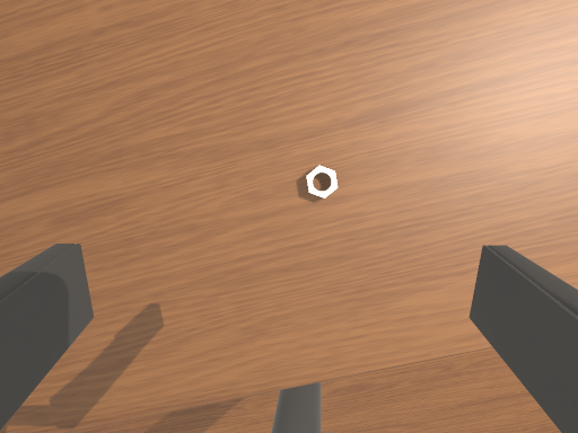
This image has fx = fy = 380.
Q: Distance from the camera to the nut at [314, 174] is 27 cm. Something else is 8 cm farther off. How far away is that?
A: 35 cm
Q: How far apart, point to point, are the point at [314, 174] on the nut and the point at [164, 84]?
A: Roughly 13 cm
